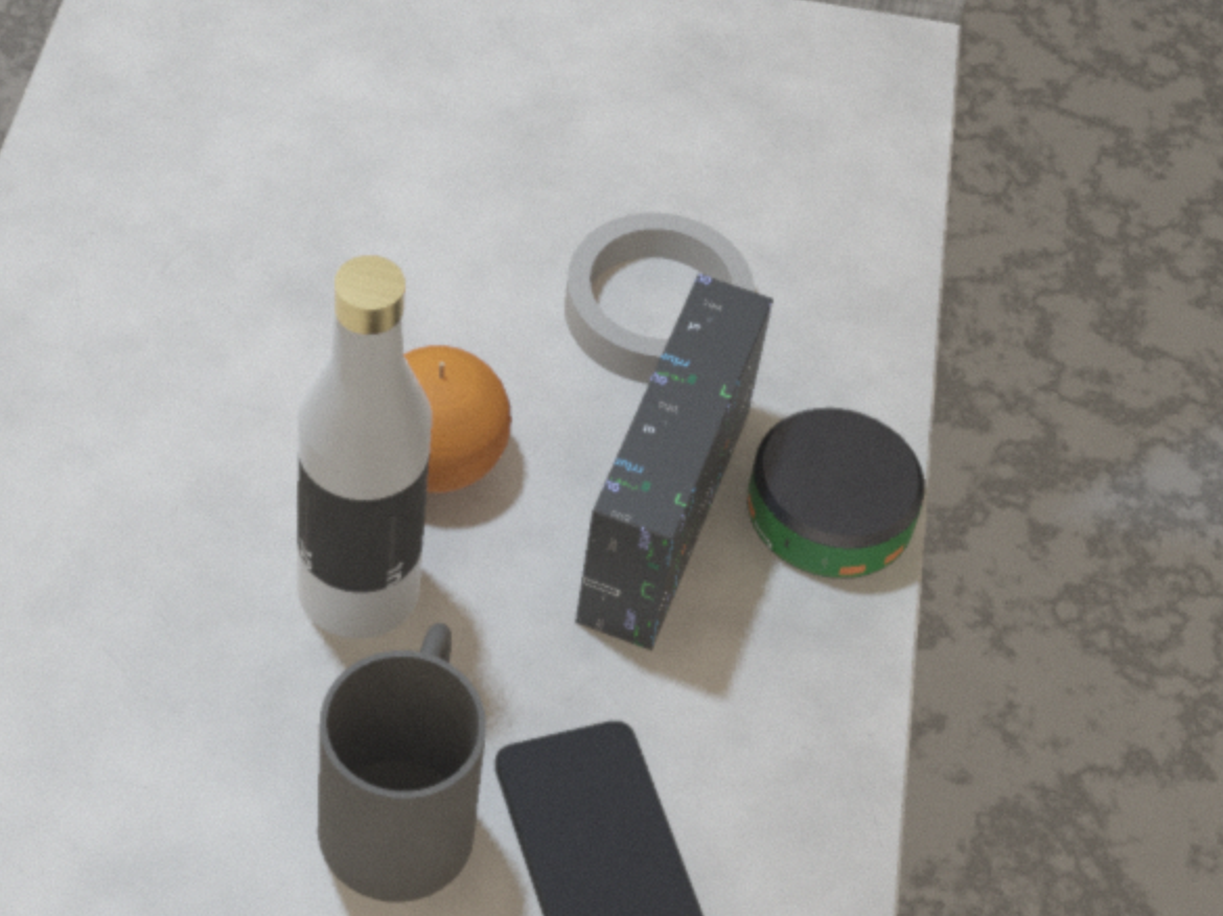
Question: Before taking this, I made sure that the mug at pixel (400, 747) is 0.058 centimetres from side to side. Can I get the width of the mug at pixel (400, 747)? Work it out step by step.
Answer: 0.058 centimetres can't be right, so I'll go by the picture.
Distance ≈ 109.7 cm
Edge pixels: (318, 763), (481, 763)
Span in the image = 481 - 318 = 163 px
Focal length ≈ 2590 px
True span = distance × span in the image / focal length = 109.7 × 163 / 2590 = 6.9 cm
